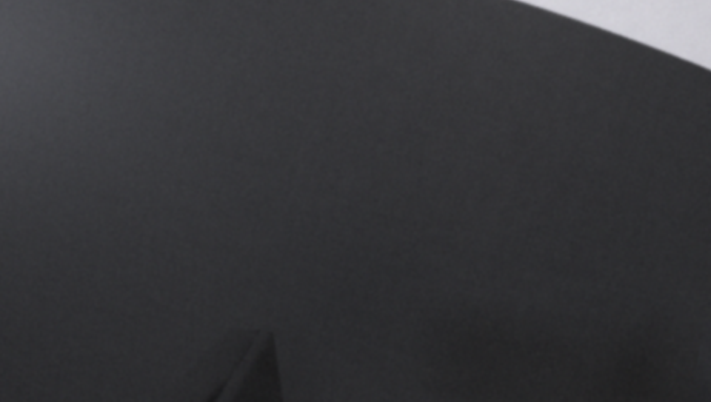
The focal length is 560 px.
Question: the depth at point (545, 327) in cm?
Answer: 11.5 cm

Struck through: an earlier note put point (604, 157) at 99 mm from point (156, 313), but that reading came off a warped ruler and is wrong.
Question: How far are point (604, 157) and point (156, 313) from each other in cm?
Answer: 10.9 cm

